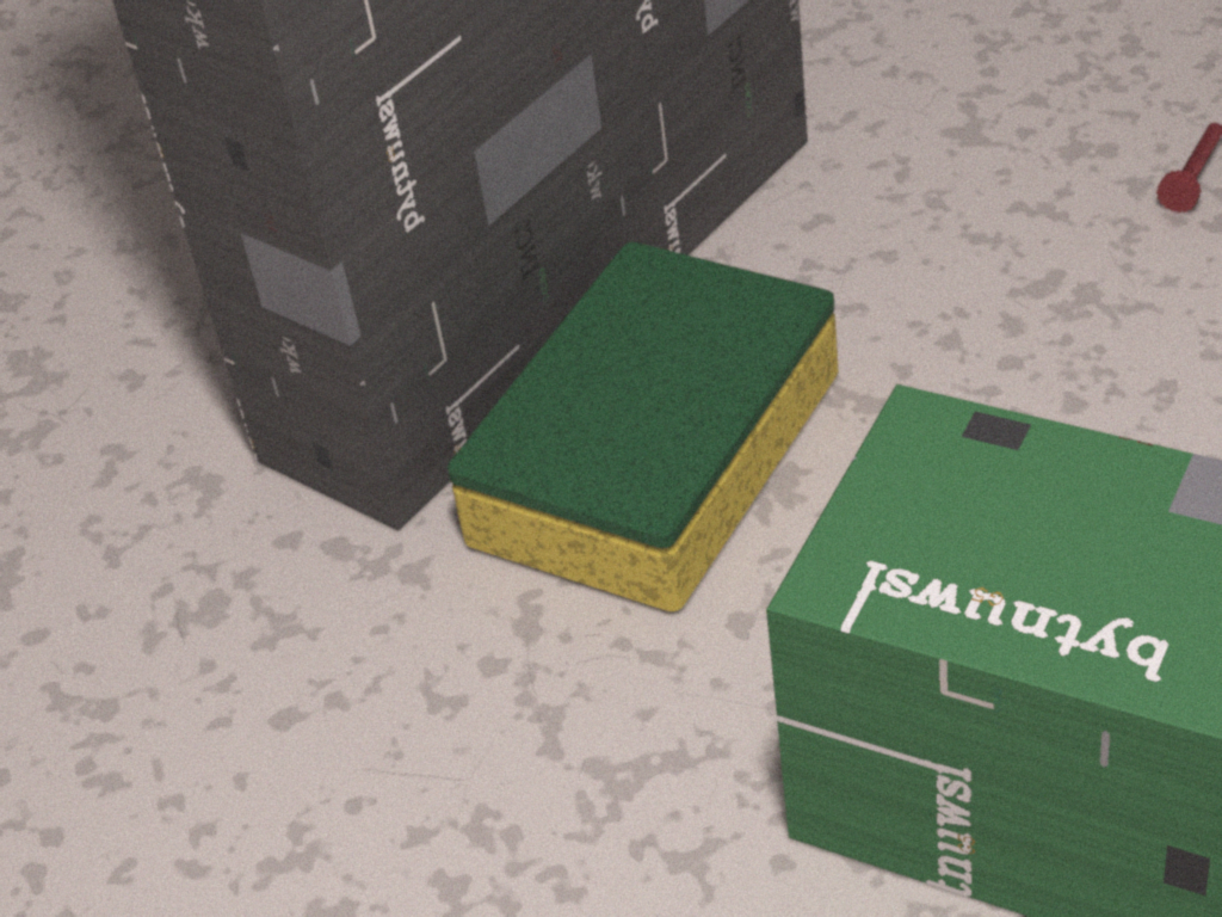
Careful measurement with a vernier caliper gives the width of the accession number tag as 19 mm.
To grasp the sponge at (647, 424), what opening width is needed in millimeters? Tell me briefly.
Probably around 69 mm.
